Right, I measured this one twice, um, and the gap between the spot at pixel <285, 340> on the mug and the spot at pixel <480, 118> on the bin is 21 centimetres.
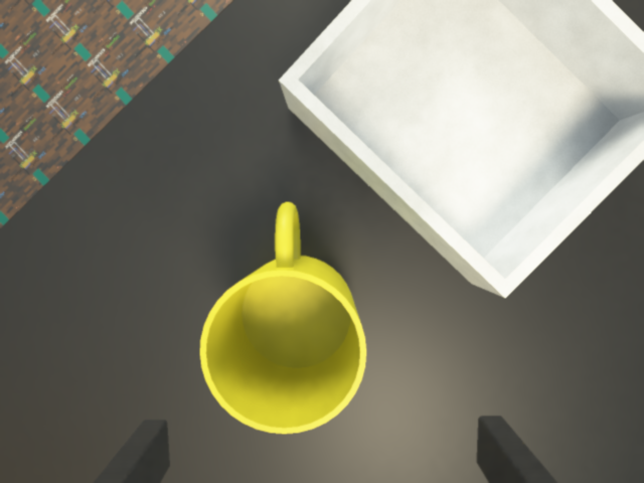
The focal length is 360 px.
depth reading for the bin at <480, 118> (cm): 25
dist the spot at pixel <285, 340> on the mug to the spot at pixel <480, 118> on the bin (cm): 21
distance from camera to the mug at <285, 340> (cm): 26
